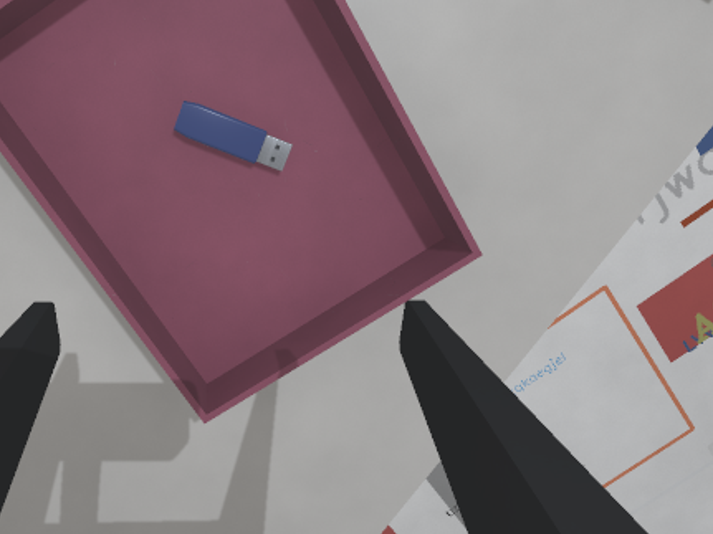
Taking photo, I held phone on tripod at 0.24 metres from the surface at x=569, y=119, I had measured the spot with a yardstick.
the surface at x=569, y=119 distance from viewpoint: 0.24 metres
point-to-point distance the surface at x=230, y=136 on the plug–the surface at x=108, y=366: 0.103 metres
